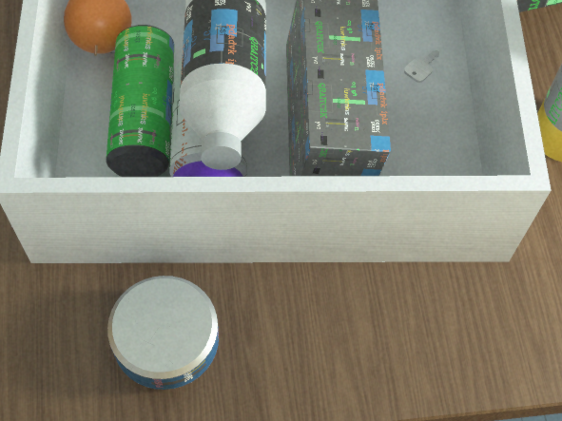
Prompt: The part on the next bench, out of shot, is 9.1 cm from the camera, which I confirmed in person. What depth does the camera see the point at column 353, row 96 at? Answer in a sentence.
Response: The point at column 353, row 96 sits 70.9 cm from the camera.

